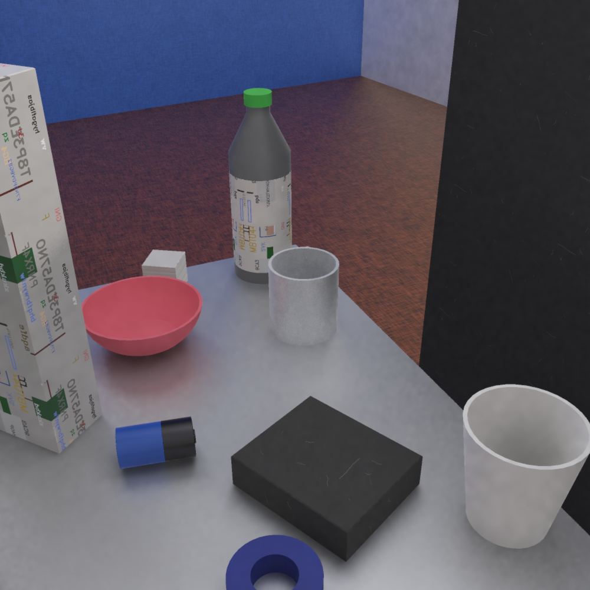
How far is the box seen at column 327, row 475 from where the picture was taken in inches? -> 20
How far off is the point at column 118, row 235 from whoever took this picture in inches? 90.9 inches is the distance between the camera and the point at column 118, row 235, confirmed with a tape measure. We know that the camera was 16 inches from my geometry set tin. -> 90.9
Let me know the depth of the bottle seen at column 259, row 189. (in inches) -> 29.6
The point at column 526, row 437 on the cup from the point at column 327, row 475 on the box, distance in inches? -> 6
